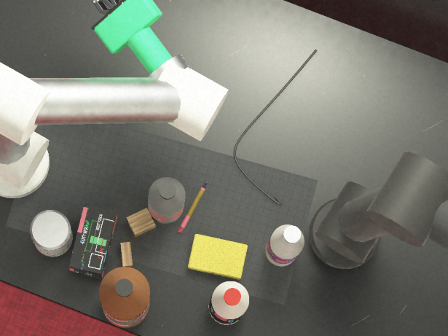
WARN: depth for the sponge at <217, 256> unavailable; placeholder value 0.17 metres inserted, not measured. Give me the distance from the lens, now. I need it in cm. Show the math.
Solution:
Actual size ≈ 6.8 cm
Opposite edges: (213, 274), (221, 239)
Size in the image = √((221 − 213)² + (274 − 239)²) = 36 px
Focal length ≈ 1680 px
Distance = focal length × actual size ÷ size in the image = 1680 × 6.8 ÷ 36 = 317.3 cm
